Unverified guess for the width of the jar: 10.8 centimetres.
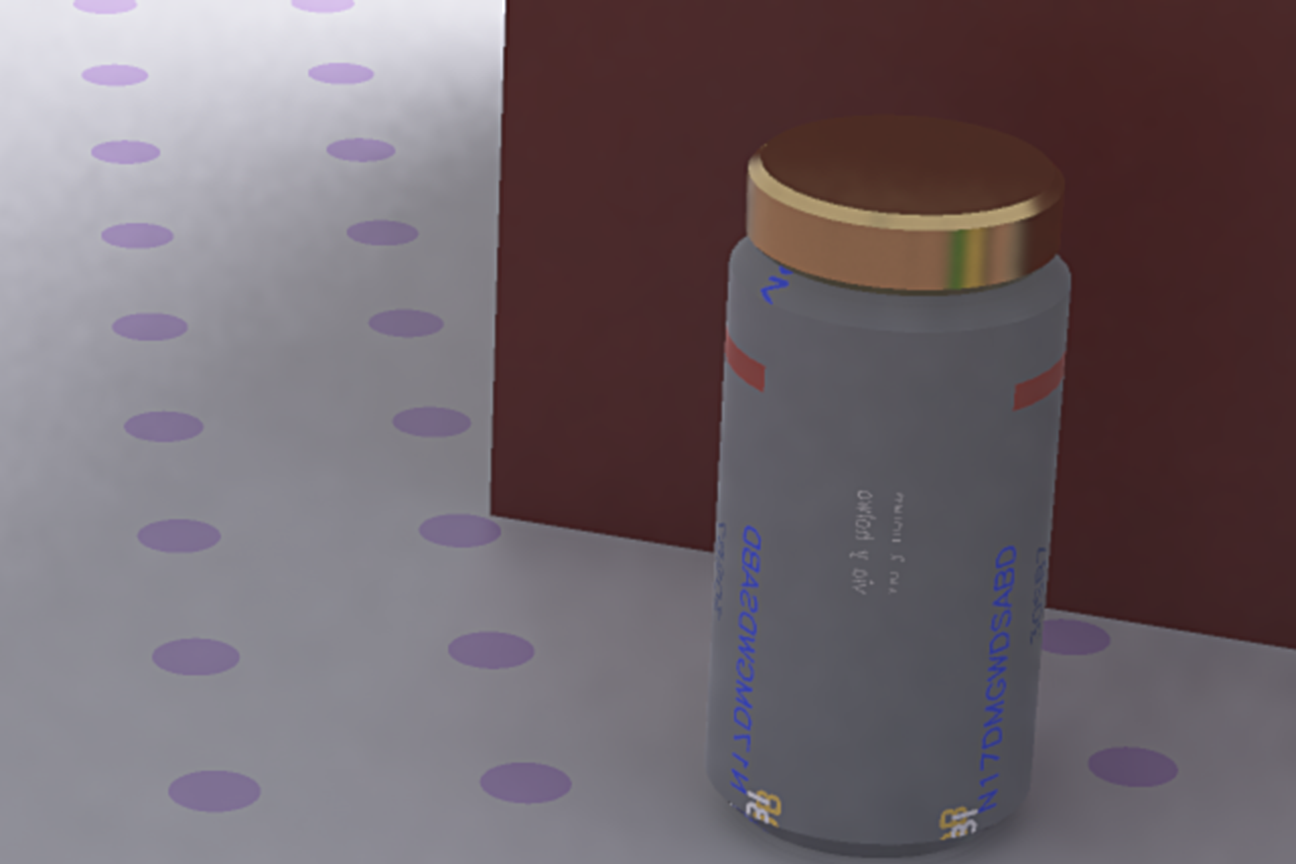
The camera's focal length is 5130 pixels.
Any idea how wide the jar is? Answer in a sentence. It's about 6 centimetres across.
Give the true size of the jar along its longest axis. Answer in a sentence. My estimate is 13.5 centimetres.
